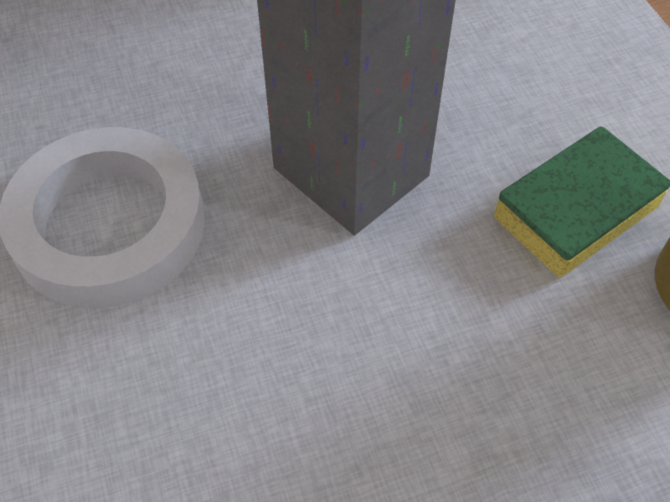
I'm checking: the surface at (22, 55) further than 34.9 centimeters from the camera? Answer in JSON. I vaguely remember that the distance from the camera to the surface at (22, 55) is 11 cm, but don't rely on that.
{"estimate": true}
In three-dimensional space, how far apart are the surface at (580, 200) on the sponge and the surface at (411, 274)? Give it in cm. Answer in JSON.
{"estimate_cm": 10.6}
